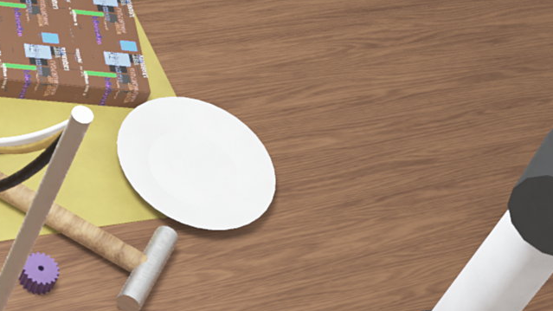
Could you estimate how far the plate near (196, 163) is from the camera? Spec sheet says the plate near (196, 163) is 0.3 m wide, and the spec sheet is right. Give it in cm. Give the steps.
Actual size = 30.0 cm (as stated)
Edge pixels: (125, 120), (268, 206)
Apparent size = sqrt((268 - 125)^2 + (206 - 120)^2) = 167 px
Focal length ≈ 1630 px
Depth = focal length * actual size / apparent size = 1630 * 30.0 / 167 = 292.8 cm
